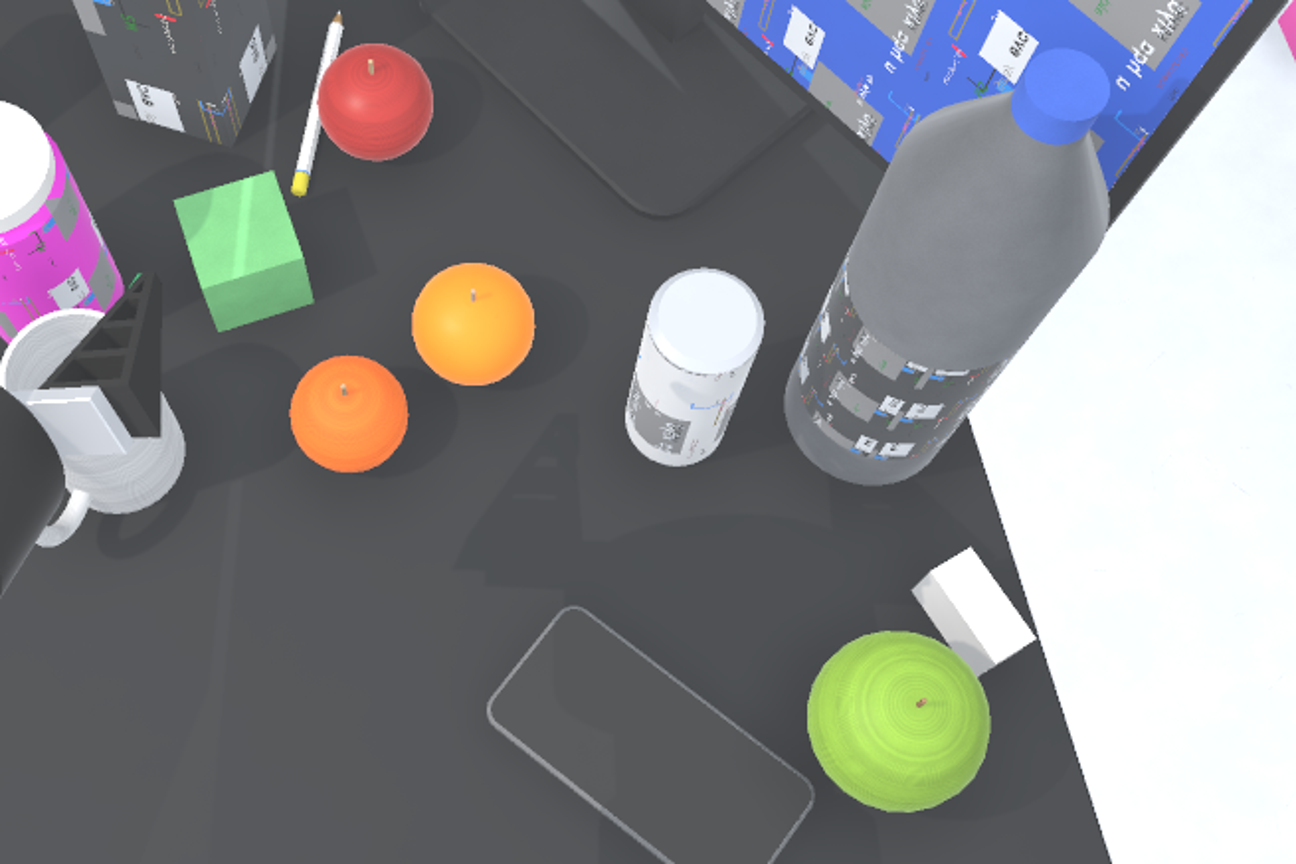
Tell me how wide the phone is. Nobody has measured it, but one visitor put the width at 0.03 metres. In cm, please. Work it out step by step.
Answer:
Distance from the camera ≈ 76.6 cm
Endpoints: (605, 815), (697, 697)
Size in the image = √((697 − 605)² + (815 − 697)²) = 150 px
Focal length ≈ 1570 px
Real size = distance from the camera × size in the image ÷ focal length = 76.6 × 150 ÷ 1570 = 7.3 cm
